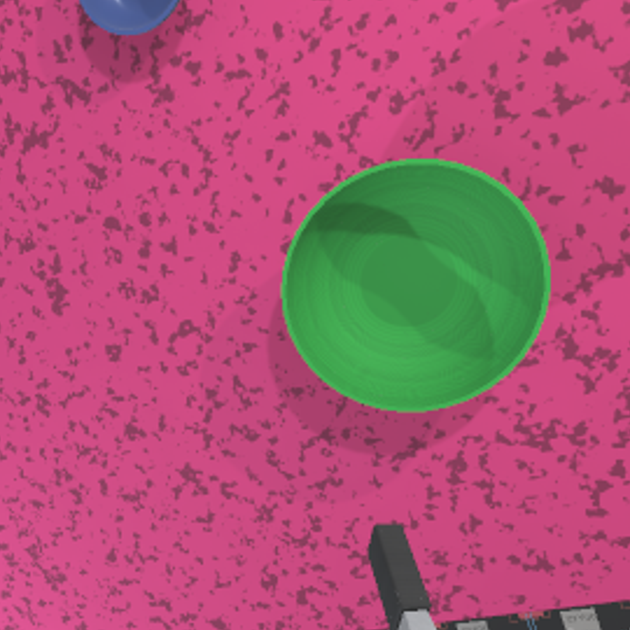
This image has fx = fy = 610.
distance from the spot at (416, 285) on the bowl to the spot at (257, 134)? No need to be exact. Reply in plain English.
I'd say 15 cm.
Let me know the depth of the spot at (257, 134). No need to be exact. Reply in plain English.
Looks like 42 cm.
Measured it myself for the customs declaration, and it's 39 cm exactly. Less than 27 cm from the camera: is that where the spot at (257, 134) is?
No.
